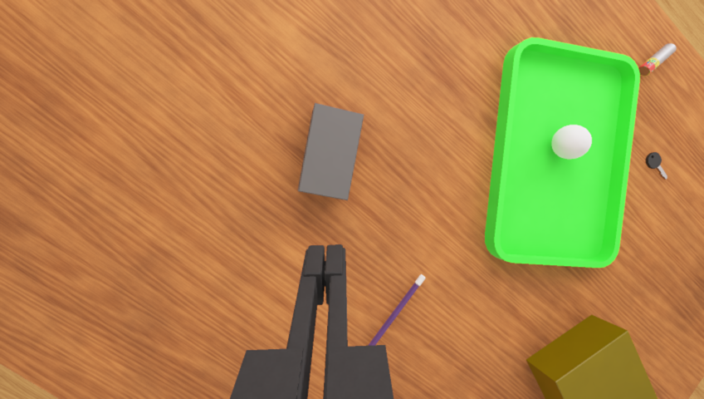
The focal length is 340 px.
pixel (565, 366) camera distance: 39 centimetres
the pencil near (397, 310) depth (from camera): 39 centimetres
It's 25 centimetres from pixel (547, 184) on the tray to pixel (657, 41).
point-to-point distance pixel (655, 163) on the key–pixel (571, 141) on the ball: 17 centimetres
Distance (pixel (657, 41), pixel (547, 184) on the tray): 25 centimetres
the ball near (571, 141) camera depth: 39 centimetres
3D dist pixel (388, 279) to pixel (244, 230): 18 centimetres
